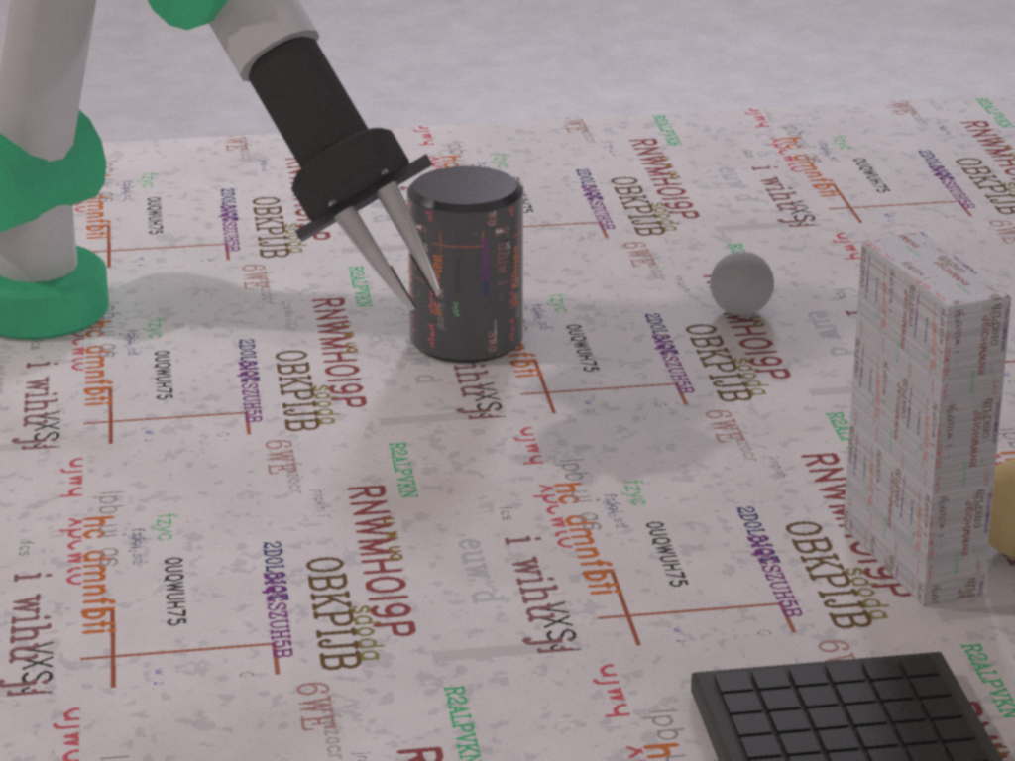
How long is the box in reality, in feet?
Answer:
0.6 ft
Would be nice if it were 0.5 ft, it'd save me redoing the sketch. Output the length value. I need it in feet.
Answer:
0.6 ft
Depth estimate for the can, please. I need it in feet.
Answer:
5.1 ft
